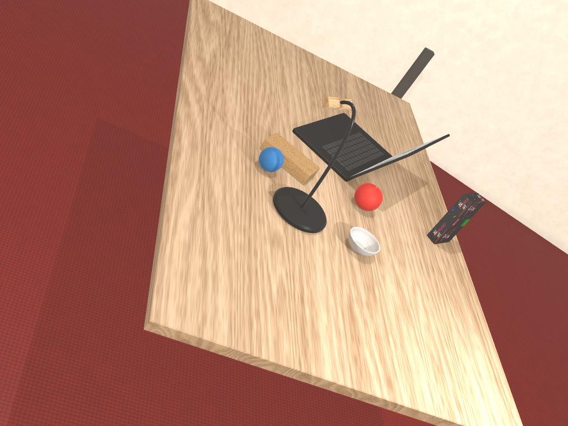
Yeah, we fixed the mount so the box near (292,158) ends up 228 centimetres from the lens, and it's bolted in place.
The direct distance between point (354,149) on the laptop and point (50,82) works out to 186 centimetres.
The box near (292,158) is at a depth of 228 centimetres.
